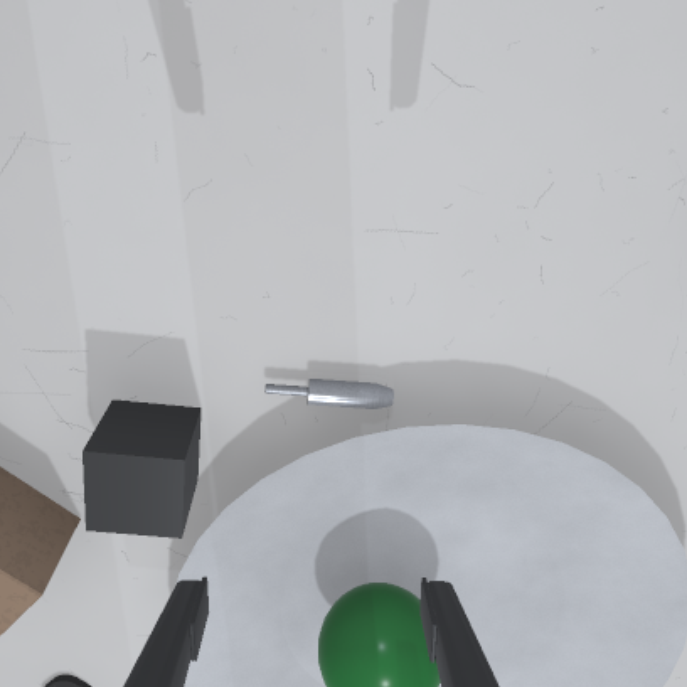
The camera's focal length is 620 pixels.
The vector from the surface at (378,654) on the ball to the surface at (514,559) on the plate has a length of 0.084 meters.
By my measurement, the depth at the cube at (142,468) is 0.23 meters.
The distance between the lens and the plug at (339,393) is 0.252 meters.
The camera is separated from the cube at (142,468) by 0.23 meters.
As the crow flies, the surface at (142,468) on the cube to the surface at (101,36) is 0.152 meters.
